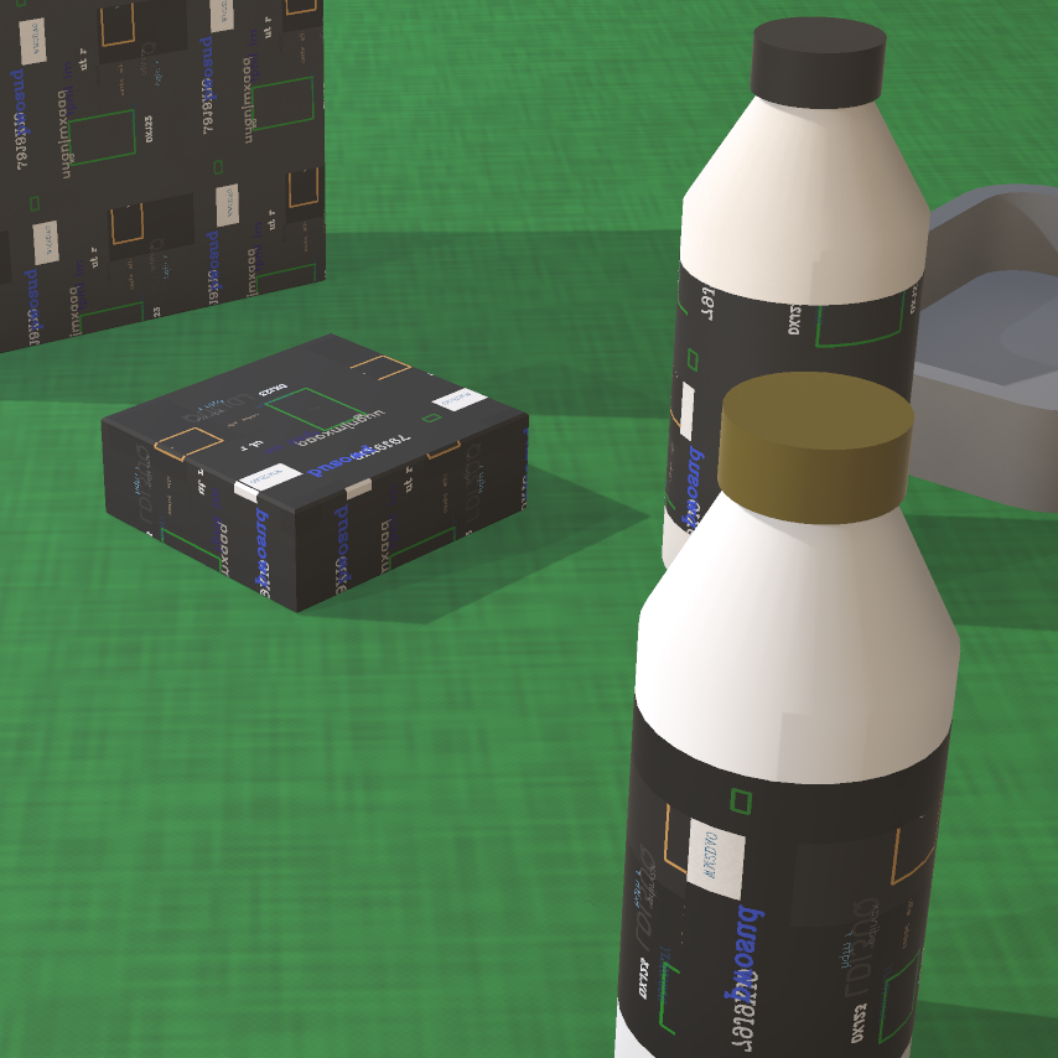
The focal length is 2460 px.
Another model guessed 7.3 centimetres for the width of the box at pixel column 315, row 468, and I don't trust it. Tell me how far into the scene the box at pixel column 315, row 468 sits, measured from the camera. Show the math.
Physical size ≈ 9.9 cm
Edges: (147, 534), (501, 403)
Size in pixels = sqrt((501 - 147)^2 + (534 - 403)^2) = 377 px
Distance = focal length * physical size / size in pixels = 2460 * 9.9 / 377 = 64.6 cm
